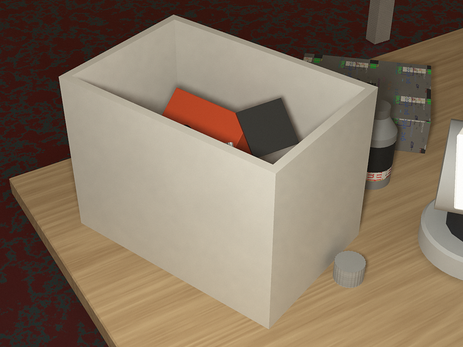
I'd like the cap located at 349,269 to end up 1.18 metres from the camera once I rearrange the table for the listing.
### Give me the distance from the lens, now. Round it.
~0.91 metres

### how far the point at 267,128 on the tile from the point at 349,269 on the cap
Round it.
~0.19 metres

